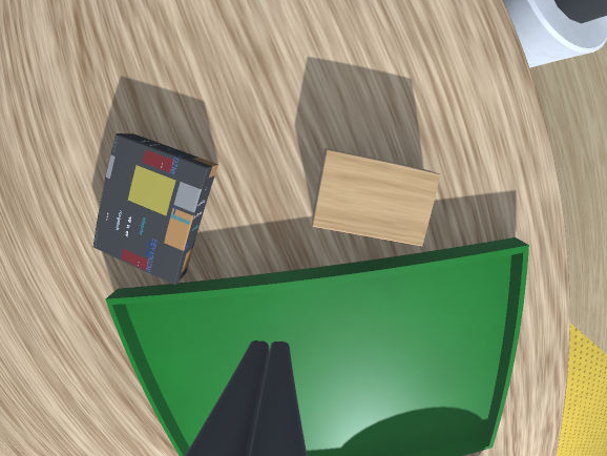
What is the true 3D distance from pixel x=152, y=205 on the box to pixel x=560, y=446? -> 2348 millimetres.
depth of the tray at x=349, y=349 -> 233 millimetres.
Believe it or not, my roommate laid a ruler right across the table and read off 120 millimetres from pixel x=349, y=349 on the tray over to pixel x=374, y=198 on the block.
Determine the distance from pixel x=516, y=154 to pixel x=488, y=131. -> 27 millimetres.
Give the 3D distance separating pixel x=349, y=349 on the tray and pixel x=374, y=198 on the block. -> 120 millimetres.
